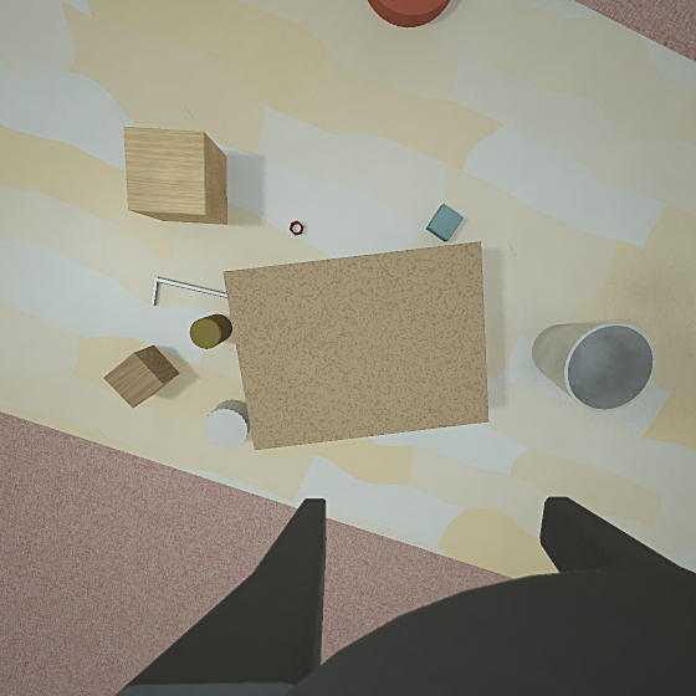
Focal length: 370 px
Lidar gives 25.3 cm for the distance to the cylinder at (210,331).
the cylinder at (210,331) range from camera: 25.3 cm
